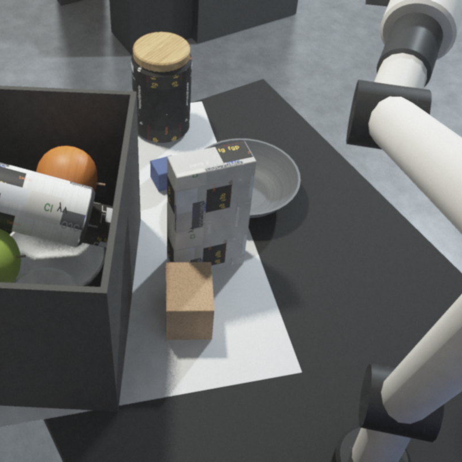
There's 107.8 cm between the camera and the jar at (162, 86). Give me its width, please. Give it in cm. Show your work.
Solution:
Distance from the camera: about 107.8 cm (given)
Endpoints: (132, 87), (190, 87)
Span in the image = 190 - 132 = 58 px
Focal length: about 730 px
Physical span = distance from the camera * span in the image / focal length = 107.8 * 58 / 730 = 8.6 cm
